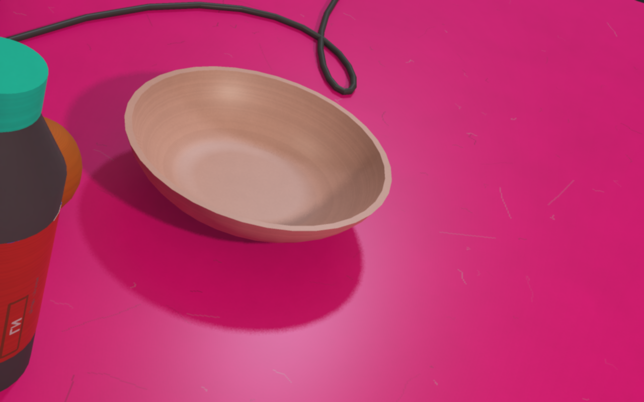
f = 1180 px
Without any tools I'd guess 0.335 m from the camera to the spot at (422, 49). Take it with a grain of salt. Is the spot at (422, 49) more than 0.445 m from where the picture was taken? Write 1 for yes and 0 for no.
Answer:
1
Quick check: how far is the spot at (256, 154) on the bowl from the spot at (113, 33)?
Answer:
Approximately 0.112 m.
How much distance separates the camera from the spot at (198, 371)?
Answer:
Approximately 0.416 m.
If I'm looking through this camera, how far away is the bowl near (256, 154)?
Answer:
Approximately 0.528 m.
